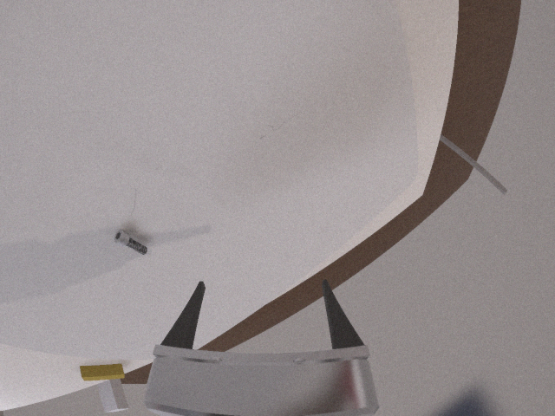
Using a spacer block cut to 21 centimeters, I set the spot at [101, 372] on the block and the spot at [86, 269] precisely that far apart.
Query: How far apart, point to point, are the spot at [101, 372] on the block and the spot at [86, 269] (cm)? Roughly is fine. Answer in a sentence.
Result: It comes to 21 centimeters.
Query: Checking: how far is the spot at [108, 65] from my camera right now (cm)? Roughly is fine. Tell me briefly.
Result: 5 centimeters.
